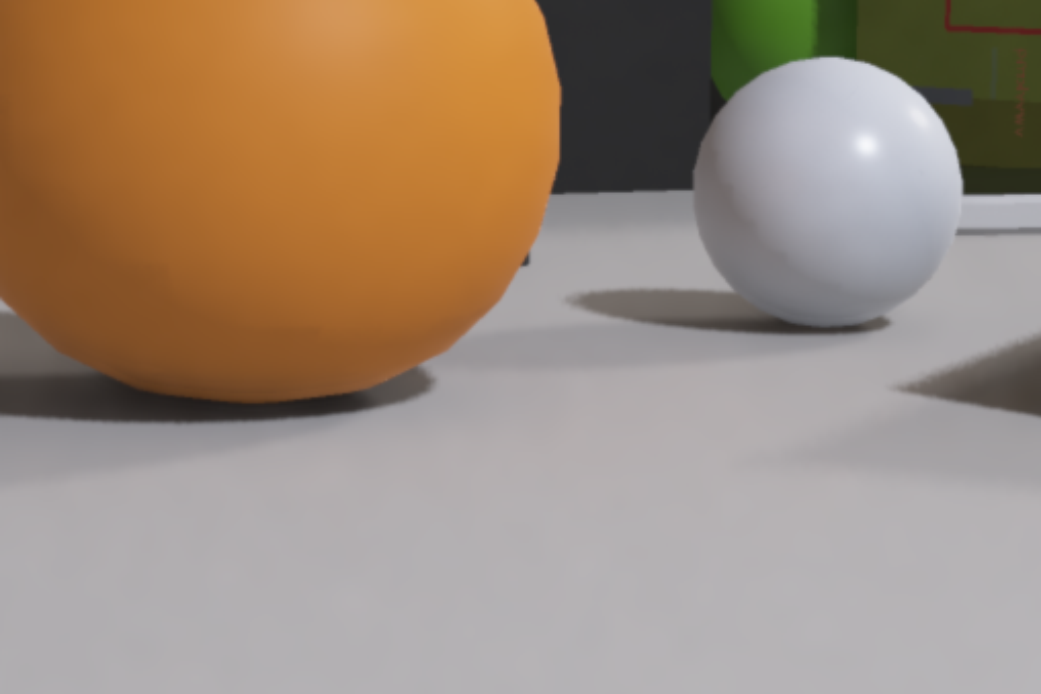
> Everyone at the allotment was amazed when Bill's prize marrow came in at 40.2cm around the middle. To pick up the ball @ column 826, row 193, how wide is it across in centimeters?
3.9
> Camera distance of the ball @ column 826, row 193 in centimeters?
38.8
